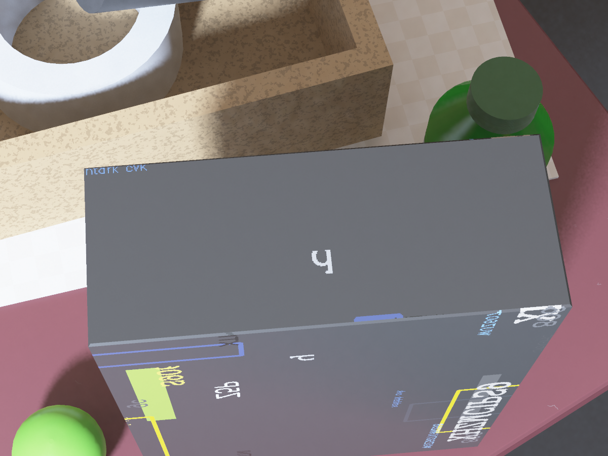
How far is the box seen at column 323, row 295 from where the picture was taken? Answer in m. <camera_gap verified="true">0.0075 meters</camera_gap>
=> I think there's been a mix-up: it looks like 0.392 meters, not 0.0075 meters.
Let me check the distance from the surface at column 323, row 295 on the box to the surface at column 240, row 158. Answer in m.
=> approximately 0.056 meters
